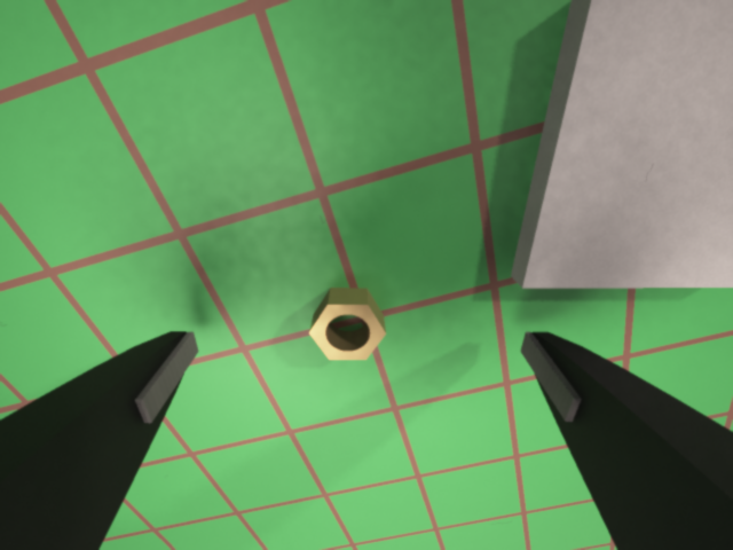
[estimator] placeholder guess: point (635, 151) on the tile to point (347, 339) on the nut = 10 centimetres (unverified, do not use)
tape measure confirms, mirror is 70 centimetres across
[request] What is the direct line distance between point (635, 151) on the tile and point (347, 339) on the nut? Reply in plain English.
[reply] It comes to 8.9 centimetres.
